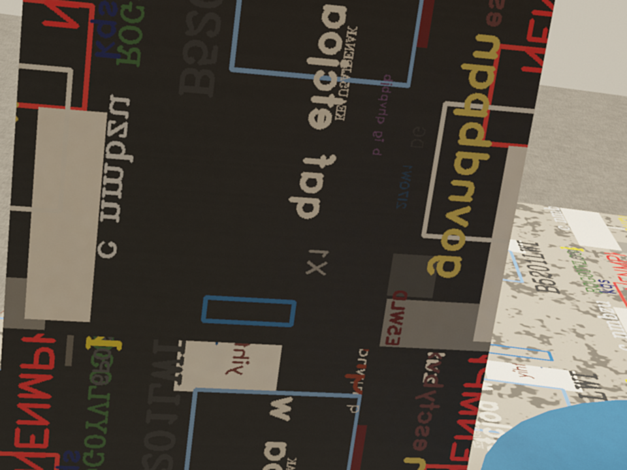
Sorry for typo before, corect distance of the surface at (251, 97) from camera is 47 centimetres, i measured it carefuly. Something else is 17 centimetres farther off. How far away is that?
64 centimetres

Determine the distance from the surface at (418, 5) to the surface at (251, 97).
7 centimetres

